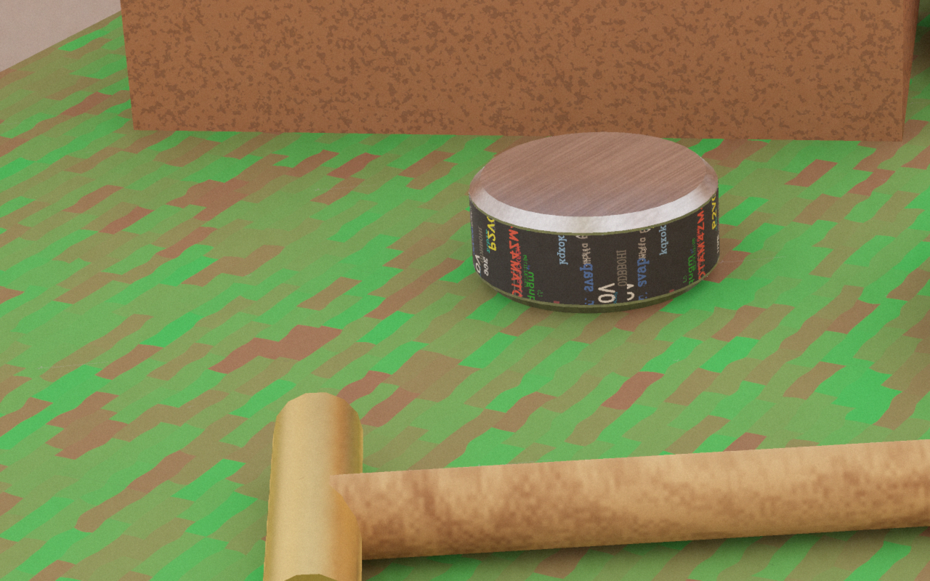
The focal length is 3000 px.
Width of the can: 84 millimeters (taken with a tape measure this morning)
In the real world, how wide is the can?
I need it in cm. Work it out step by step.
Physical span = 8.4 cm (given)
Answer: 8.4 cm
